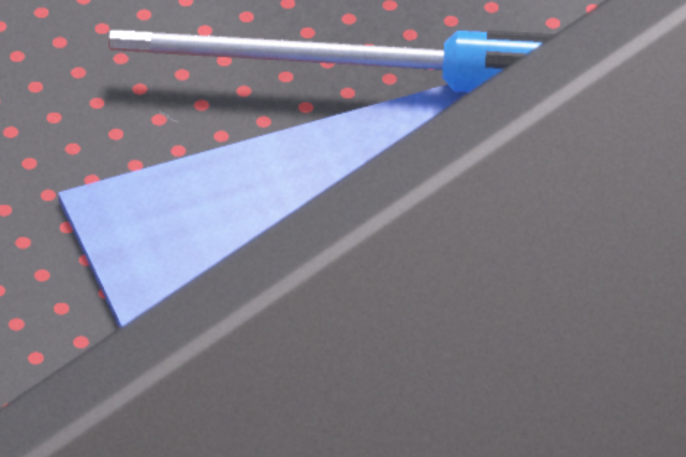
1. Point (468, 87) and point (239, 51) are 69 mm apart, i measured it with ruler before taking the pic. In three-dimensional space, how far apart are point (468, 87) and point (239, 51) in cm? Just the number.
6.9
